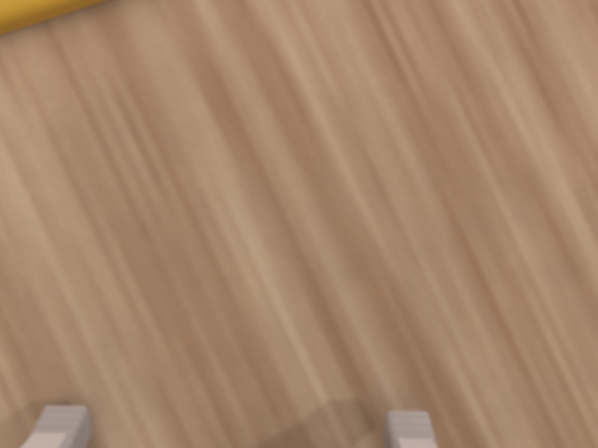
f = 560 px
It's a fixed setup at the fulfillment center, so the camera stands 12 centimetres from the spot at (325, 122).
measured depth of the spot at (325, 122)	12 centimetres
